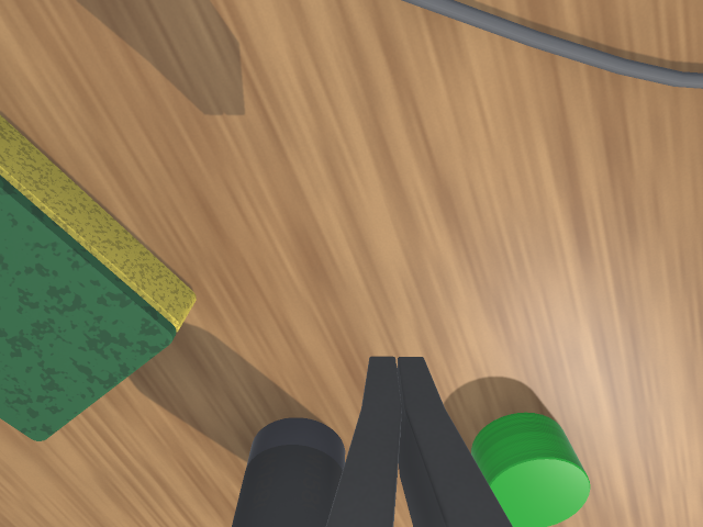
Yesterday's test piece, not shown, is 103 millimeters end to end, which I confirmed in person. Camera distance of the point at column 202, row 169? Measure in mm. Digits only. 156
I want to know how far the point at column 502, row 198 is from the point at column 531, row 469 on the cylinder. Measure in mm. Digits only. 105
